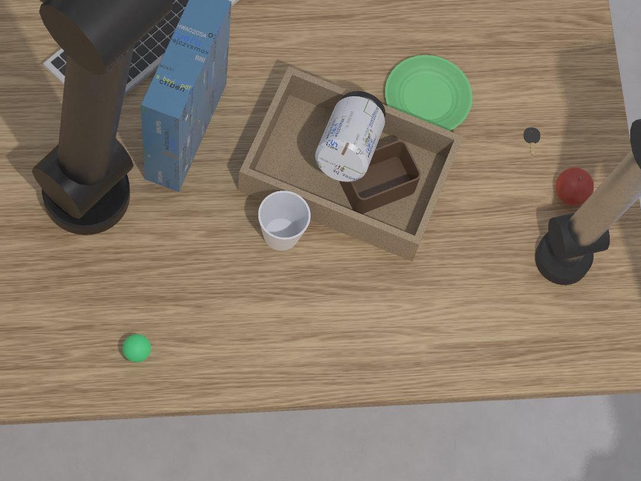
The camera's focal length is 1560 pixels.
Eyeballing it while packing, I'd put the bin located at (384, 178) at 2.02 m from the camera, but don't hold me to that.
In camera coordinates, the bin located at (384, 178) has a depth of 2.5 m.
